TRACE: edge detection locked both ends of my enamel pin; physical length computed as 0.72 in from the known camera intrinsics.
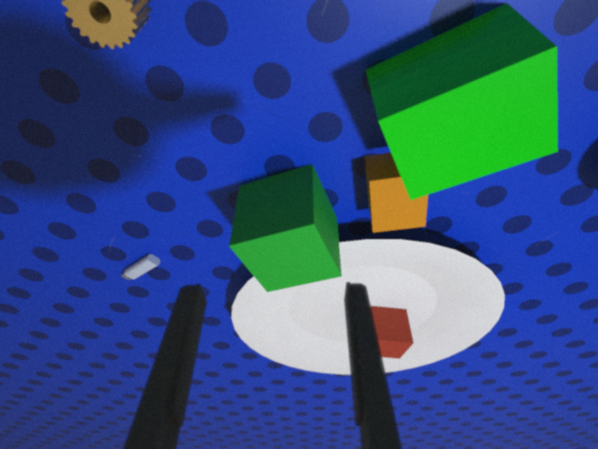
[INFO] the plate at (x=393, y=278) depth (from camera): 12 in
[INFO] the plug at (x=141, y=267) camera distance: 12 in
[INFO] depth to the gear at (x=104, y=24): 6 in
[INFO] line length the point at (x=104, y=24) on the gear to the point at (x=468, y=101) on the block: 6 in
